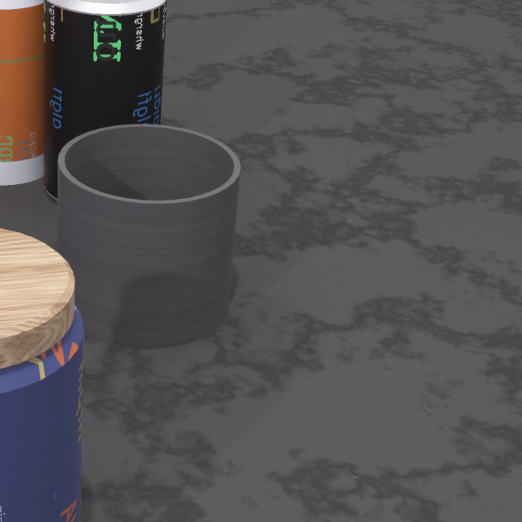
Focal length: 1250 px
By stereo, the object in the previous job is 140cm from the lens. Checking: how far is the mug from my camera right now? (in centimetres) Approximately 56cm.
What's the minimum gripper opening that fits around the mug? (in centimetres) 8.3cm wide.
